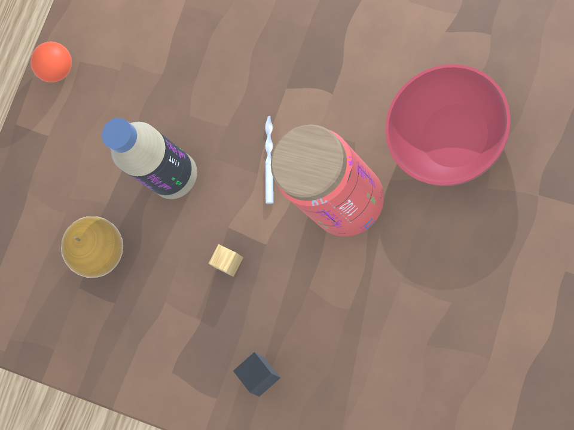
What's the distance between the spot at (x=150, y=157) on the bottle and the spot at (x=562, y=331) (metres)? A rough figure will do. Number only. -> 0.4
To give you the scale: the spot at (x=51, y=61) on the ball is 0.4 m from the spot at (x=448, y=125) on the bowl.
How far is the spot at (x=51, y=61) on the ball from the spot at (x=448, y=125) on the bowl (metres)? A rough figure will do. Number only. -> 0.4
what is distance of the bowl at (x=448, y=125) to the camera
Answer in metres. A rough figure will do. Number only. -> 1.3
